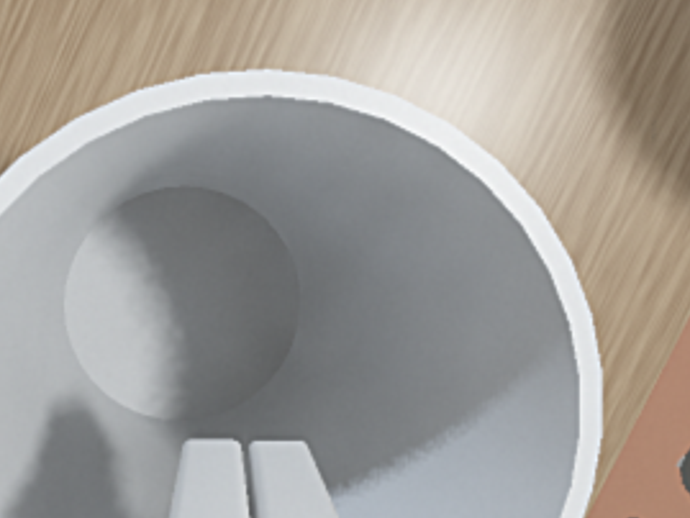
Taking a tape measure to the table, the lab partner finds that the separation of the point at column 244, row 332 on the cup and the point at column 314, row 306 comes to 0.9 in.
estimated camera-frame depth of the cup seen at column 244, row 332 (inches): 9.7
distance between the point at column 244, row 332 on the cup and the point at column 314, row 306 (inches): 0.9
